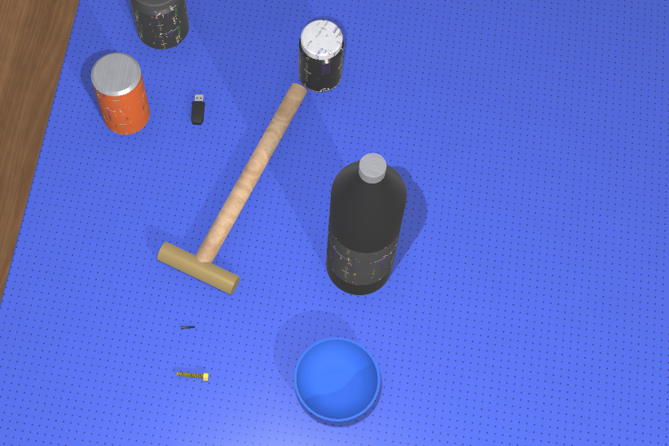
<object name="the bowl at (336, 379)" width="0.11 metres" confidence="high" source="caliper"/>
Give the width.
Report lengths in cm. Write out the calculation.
Real span = 11.0 cm (from the question)
No estimate is needed, so the answer is 11.0 cm.
